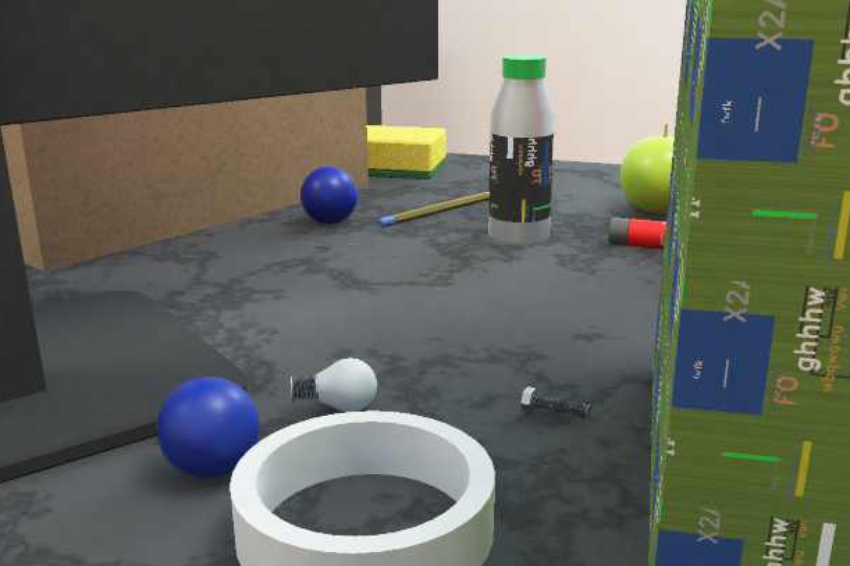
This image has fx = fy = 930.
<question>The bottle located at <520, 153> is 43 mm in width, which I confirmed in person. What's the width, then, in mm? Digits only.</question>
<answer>43</answer>
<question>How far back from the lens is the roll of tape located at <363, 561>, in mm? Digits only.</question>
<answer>290</answer>
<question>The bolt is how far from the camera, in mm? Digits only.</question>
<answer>419</answer>
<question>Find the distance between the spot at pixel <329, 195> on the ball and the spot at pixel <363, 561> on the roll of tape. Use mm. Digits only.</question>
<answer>424</answer>
